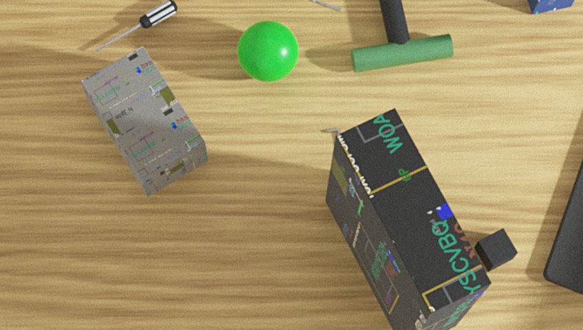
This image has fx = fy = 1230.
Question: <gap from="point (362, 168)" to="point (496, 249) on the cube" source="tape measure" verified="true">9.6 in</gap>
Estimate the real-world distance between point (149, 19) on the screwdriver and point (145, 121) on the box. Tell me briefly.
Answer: It comes to 5.8 in.

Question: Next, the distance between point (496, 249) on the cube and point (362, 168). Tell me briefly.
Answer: From what you told me, 9.6 in.

